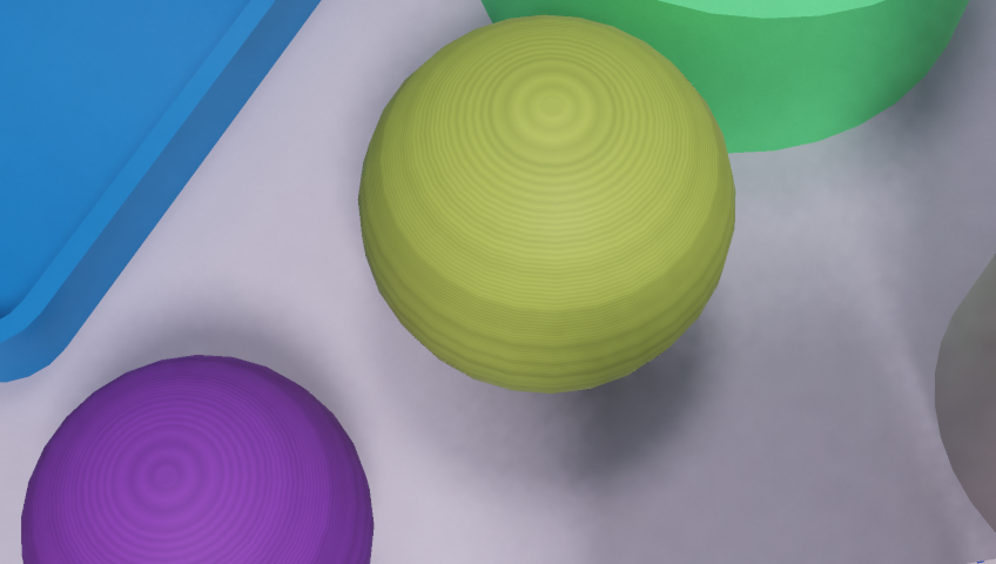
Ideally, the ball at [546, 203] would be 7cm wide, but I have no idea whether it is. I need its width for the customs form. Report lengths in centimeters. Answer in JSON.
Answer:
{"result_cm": 6.4}
